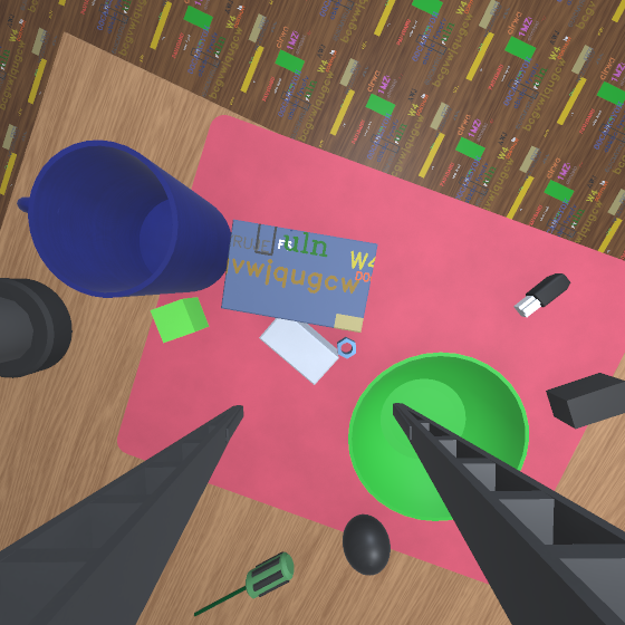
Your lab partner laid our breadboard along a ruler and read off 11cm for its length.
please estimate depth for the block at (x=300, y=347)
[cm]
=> 22
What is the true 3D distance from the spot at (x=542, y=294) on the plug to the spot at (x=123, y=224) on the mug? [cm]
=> 35
